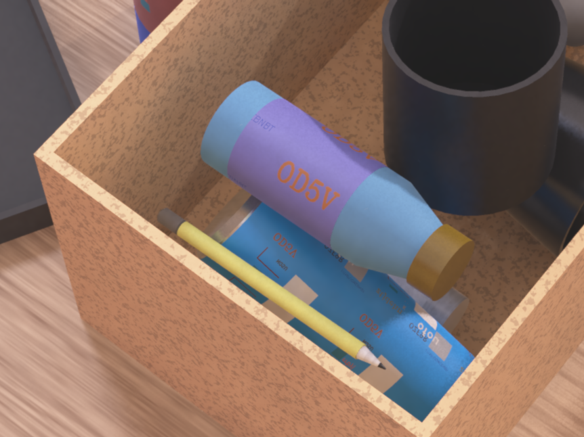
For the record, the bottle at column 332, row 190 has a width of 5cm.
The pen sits 97cm from the camera.
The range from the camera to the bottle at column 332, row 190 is 94cm.
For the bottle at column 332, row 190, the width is 5cm.
